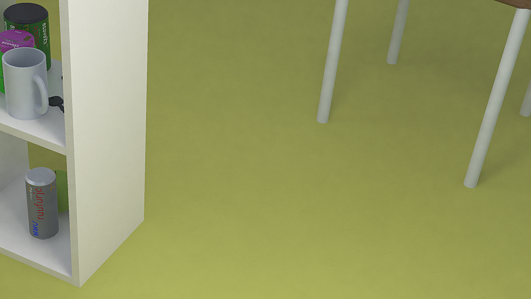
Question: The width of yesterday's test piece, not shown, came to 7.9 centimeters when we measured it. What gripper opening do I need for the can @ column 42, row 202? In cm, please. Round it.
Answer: roughly 5 centimeters

